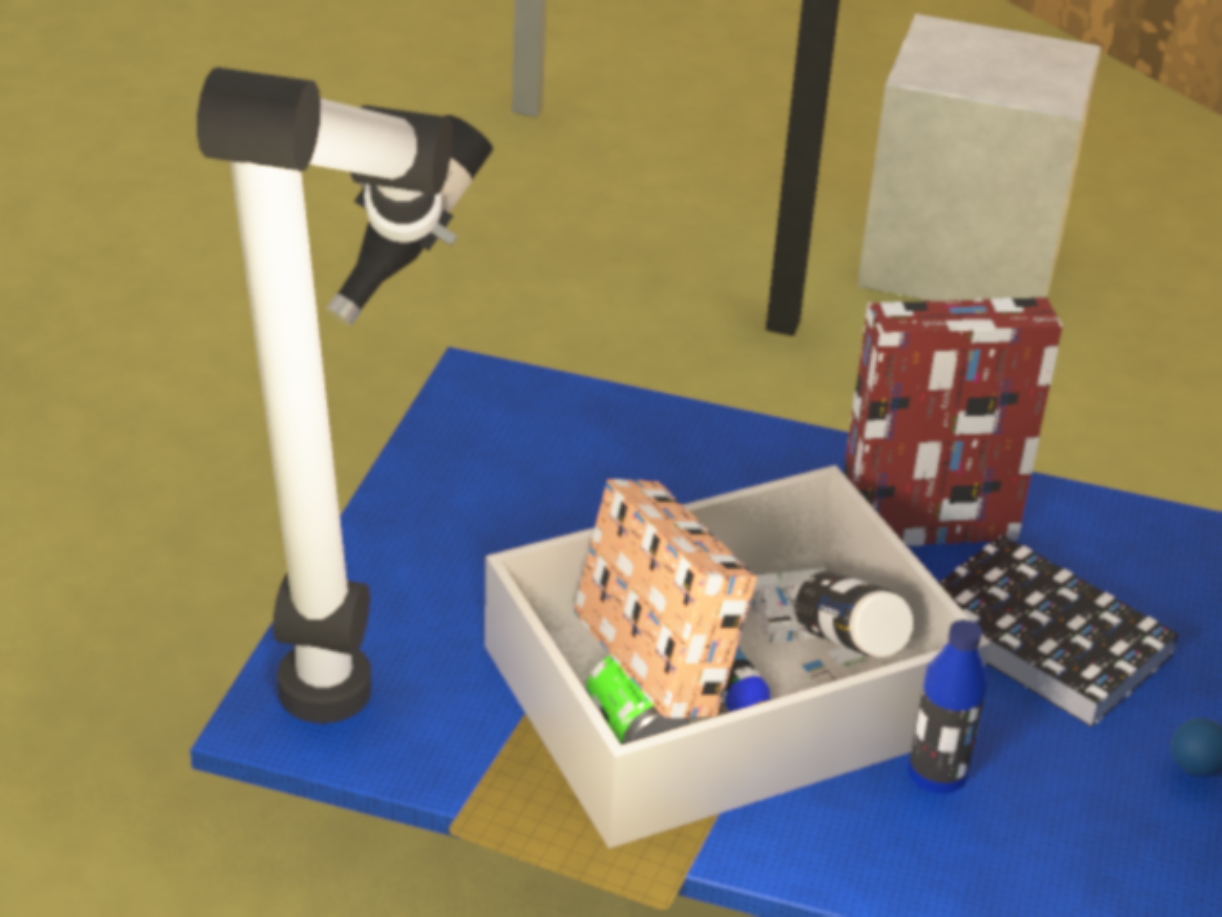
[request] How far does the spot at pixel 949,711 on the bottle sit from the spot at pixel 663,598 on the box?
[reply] 29 cm
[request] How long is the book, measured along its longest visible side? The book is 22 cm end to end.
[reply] 22 cm
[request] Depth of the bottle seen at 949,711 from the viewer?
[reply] 201 cm
